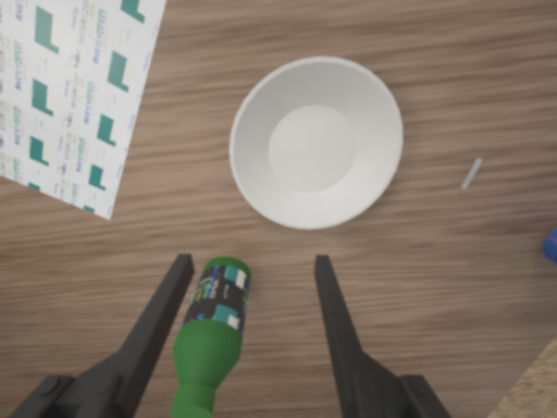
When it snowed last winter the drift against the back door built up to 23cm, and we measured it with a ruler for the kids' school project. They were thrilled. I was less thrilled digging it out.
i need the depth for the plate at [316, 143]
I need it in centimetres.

About 19.7 cm.

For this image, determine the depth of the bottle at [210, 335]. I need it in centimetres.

About 18.4 cm.

